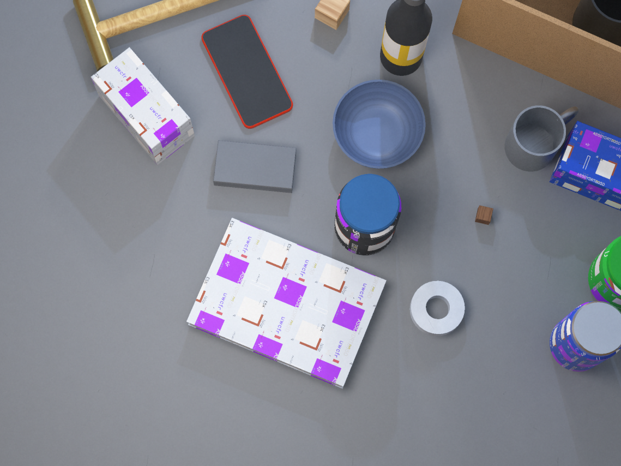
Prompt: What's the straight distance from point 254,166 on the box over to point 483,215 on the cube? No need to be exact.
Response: Approx. 0.3 meters.

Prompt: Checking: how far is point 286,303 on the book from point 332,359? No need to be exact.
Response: Approx. 0.1 meters.

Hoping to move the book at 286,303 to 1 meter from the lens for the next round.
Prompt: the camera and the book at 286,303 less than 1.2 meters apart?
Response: No.

